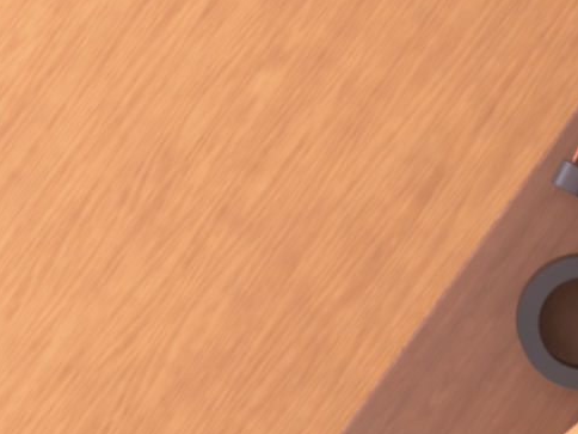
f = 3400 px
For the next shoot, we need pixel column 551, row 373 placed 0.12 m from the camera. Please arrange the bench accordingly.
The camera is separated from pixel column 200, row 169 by 3.5 m.
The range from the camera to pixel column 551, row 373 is 2.76 m.
